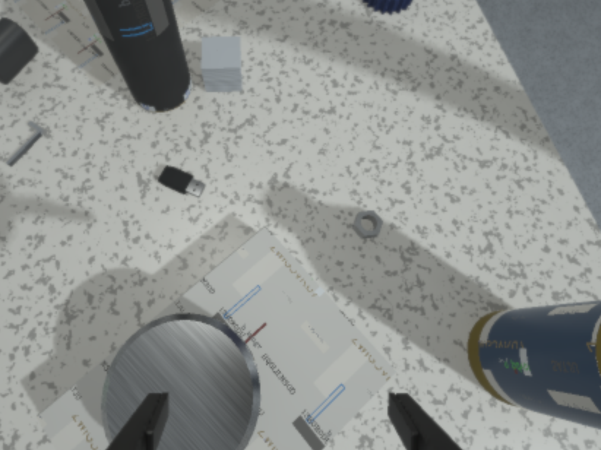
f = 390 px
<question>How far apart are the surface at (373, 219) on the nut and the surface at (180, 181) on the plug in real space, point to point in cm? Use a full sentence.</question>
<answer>Measured in 3D, the distance from the surface at (373, 219) on the nut to the surface at (180, 181) on the plug is 15.3 cm.</answer>
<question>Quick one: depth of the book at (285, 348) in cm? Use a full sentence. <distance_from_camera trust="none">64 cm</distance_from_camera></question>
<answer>The distance between the lens and the book at (285, 348) is 25 cm.</answer>
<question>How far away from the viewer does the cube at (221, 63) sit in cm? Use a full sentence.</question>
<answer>The distance between the lens and the cube at (221, 63) is 30.1 cm.</answer>
